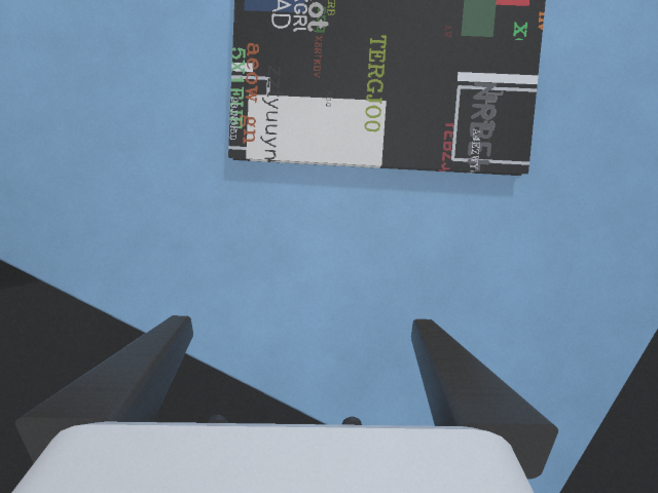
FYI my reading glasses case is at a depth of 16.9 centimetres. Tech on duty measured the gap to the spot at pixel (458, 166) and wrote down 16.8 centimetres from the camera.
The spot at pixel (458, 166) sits 16.8 centimetres from the camera.
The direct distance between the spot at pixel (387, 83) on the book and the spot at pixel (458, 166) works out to 4.9 centimetres.
